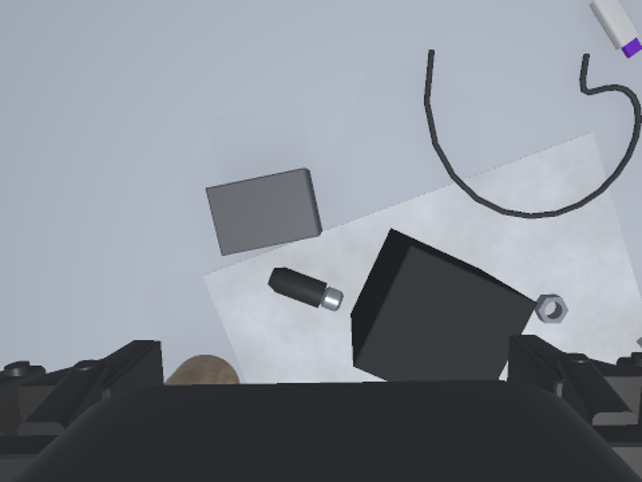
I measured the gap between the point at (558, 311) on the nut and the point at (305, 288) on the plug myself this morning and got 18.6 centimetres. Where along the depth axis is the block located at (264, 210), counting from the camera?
about 27.6 centimetres
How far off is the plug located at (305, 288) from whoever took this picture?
about 30.1 centimetres
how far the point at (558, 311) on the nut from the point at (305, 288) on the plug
18.6 centimetres
